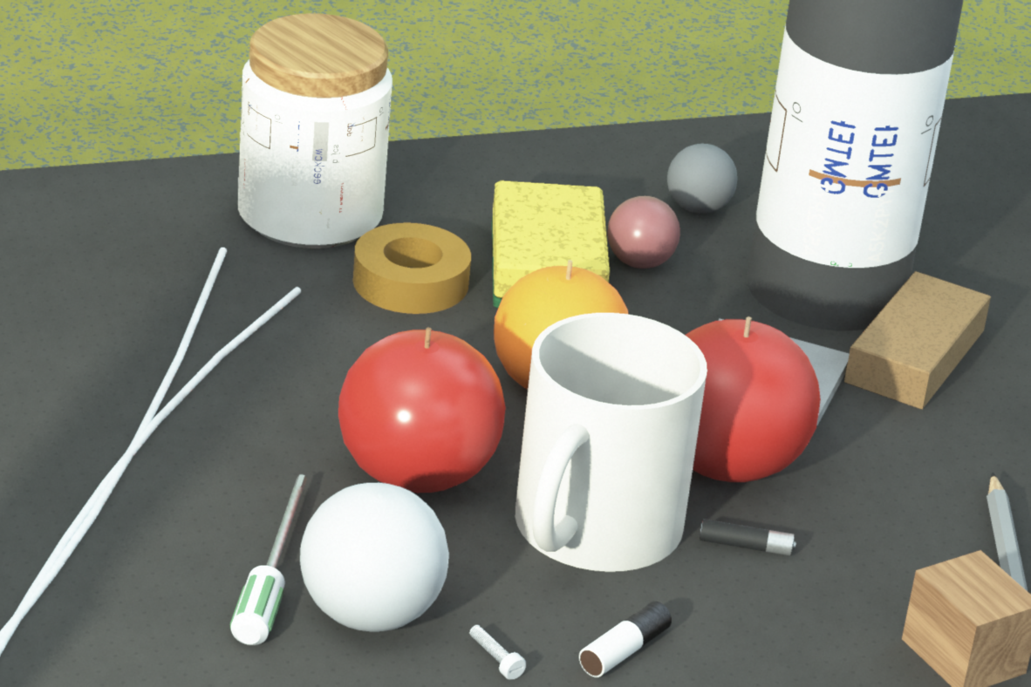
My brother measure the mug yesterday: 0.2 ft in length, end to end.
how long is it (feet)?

0.2 ft

